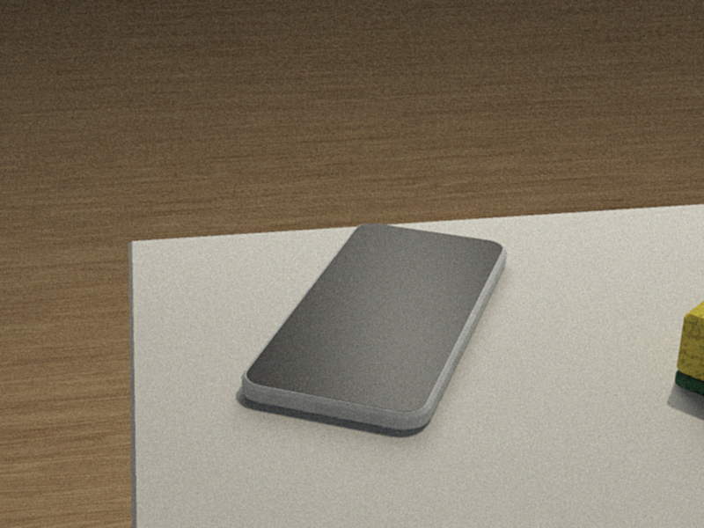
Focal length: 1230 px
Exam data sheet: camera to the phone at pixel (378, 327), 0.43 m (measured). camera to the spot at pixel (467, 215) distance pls It's 1.757 m away.
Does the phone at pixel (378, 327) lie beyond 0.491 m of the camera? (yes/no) No.
